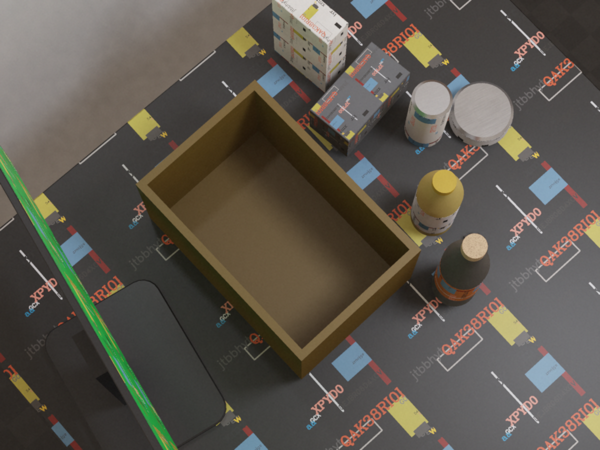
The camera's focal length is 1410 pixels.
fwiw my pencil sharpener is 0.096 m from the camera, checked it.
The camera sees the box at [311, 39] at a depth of 1.8 m.
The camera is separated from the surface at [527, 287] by 1.9 m.
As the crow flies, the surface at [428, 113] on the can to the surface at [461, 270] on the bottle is 0.2 m.
